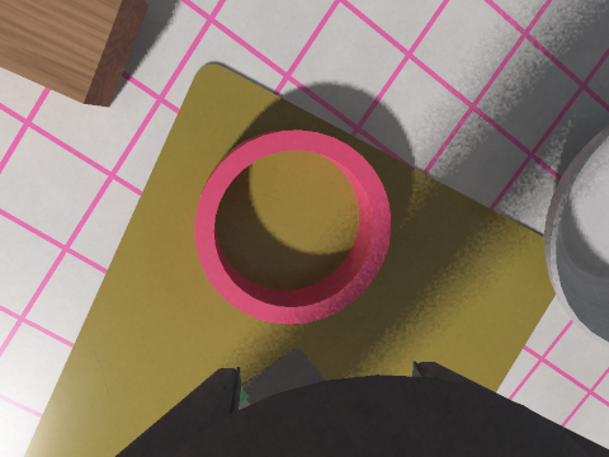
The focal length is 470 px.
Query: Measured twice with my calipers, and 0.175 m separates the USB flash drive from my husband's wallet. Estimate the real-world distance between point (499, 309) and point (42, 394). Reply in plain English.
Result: About 0.258 m.
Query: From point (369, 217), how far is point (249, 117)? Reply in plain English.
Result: Looks like 0.077 m.
